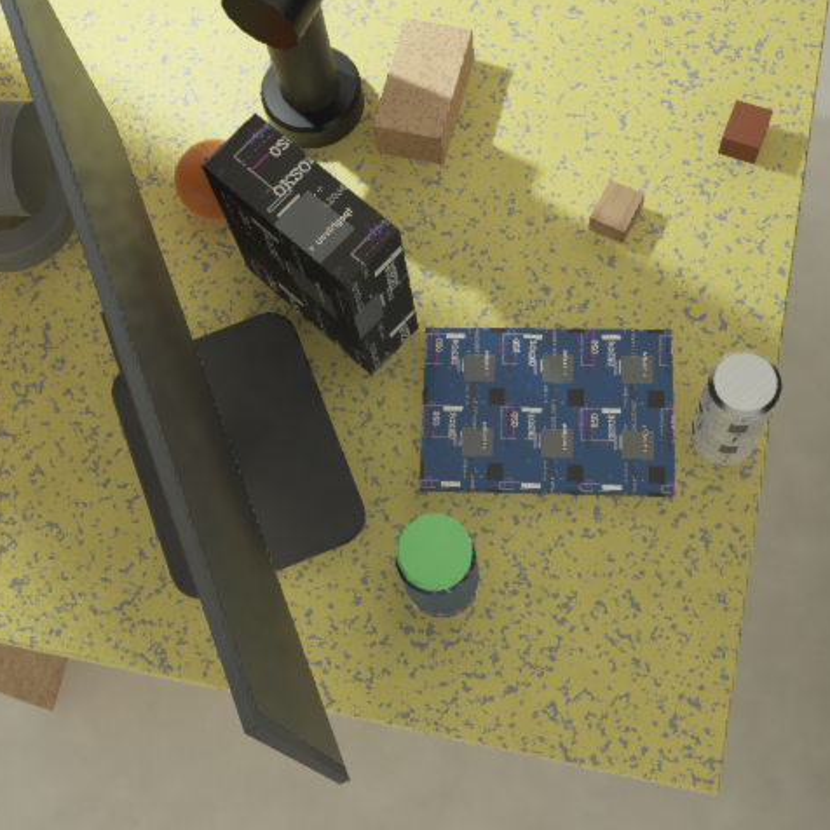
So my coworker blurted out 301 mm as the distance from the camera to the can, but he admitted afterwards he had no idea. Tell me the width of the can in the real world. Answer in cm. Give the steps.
Distance ≈ 102.9 cm
Edge pixels: (703, 393), (764, 423)
Size in pixels = √((764 - 703)² + (423 - 393)²) = 68 px
Focal length ≈ 1400 px
Actual size = distance · size in pixels / focal length = 102.9 · 68 / 1400 = 5.0 cm
